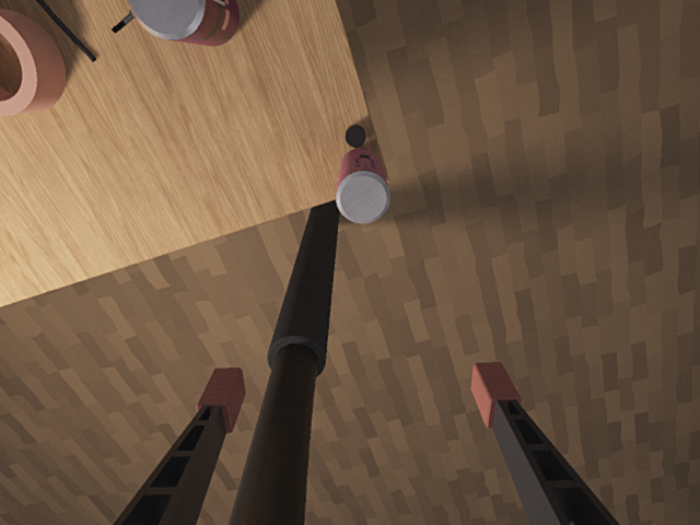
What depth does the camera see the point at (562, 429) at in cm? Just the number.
166.6
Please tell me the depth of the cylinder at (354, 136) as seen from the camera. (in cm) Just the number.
48
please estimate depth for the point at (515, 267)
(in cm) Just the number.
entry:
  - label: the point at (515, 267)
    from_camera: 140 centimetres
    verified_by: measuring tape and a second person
140
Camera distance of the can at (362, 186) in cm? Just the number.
40.4
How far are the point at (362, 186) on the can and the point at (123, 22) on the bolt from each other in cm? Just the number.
33.5
